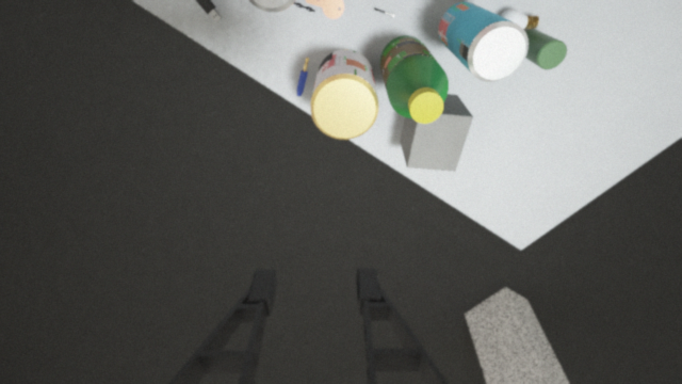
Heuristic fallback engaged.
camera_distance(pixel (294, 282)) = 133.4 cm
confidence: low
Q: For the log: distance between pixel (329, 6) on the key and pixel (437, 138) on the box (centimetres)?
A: I'd say 20.2 cm.
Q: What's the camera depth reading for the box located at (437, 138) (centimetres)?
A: Roughly 42.5 cm.
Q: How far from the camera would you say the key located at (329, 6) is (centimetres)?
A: The depth is 40.7 cm.
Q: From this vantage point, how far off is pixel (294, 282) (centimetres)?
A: The depth is 164.1 cm.
